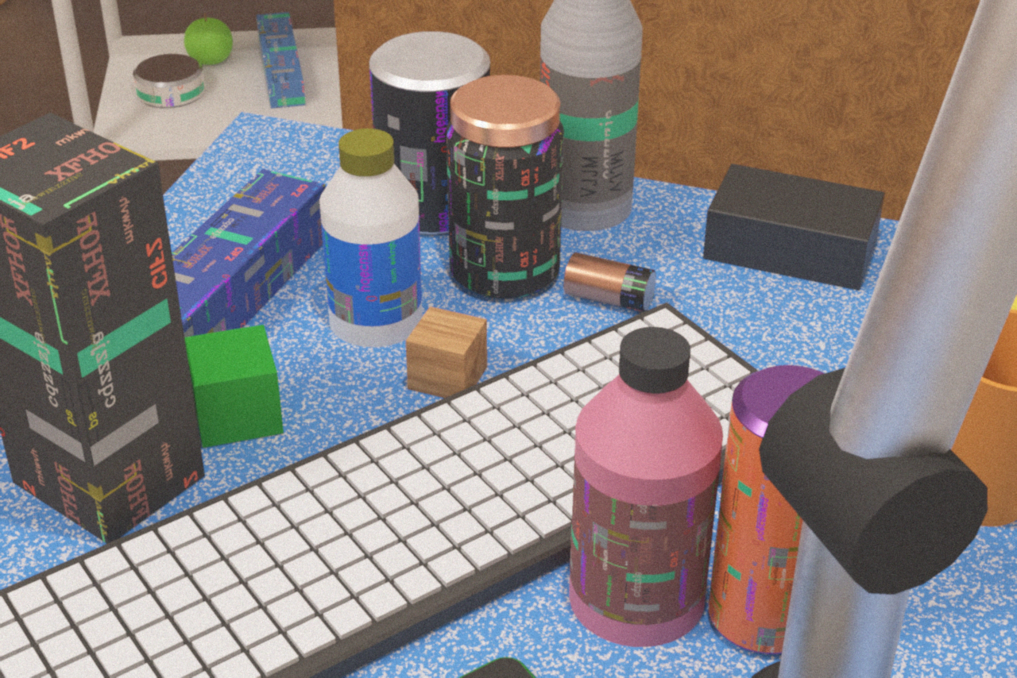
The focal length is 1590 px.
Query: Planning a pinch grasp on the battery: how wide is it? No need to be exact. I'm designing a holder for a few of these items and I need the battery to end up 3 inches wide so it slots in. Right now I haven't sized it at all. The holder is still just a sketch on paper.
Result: Close to 1 inch.
